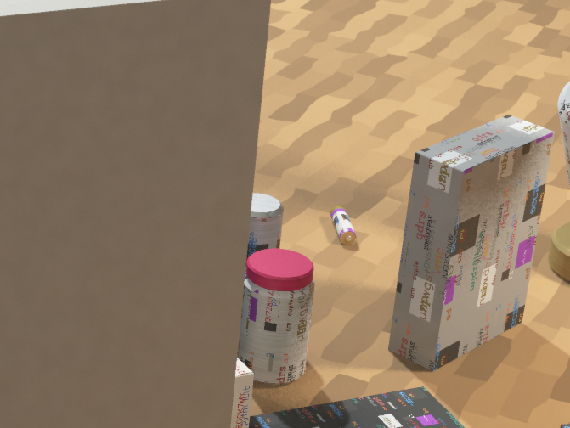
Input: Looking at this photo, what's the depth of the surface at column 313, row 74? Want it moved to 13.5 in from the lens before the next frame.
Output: Somewhere near 99.3 in.
